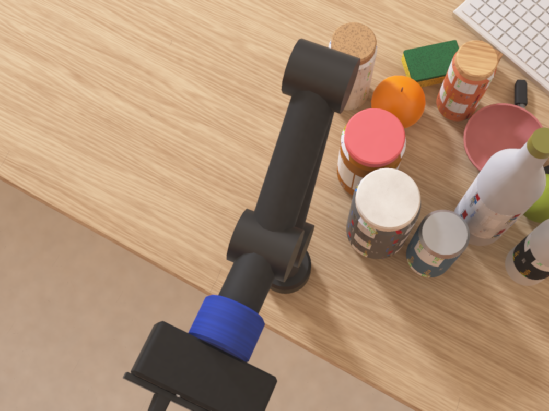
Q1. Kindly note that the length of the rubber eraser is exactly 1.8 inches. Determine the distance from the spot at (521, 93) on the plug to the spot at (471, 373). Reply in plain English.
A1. About 17 inches, straight-line.

